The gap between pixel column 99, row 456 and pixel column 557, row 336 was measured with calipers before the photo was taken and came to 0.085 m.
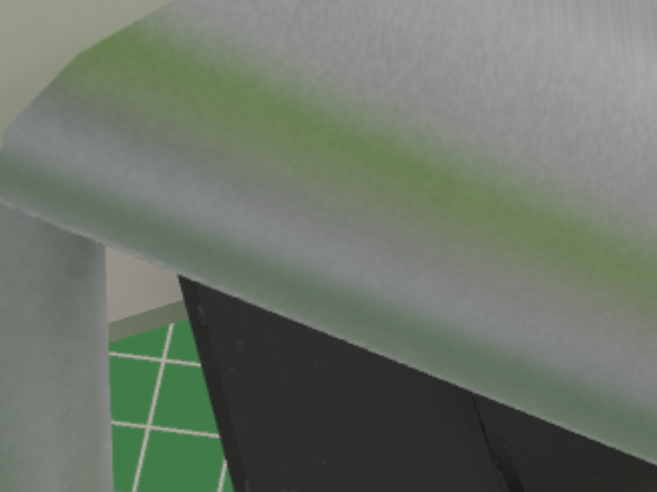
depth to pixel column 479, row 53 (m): 0.297
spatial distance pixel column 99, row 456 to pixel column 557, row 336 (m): 0.085
